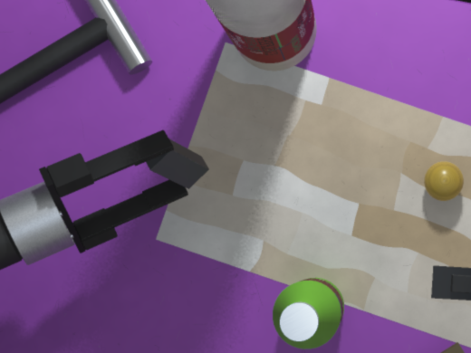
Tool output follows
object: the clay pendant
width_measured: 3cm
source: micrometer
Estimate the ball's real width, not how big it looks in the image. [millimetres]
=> 39 millimeters
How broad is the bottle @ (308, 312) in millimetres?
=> 61 millimeters
